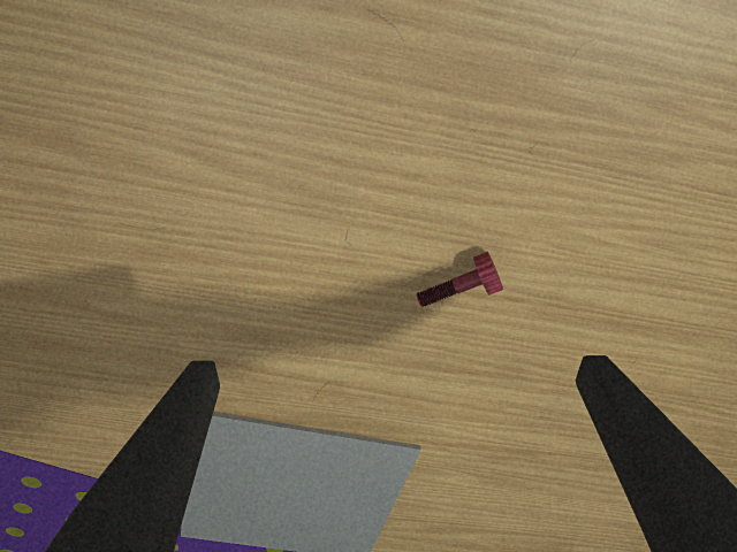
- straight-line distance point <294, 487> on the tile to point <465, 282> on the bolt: 0.15 m
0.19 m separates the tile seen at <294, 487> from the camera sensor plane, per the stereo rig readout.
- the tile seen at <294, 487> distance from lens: 0.19 m
